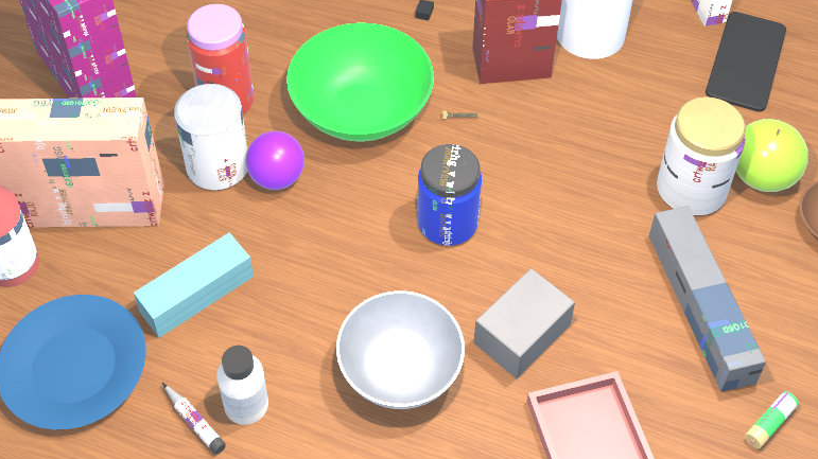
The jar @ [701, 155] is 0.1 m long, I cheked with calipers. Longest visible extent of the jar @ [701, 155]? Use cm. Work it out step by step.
Actual size ≈ 10.0 cm (as stated)
There's nothing to calculate: the length is 10.0 cm.
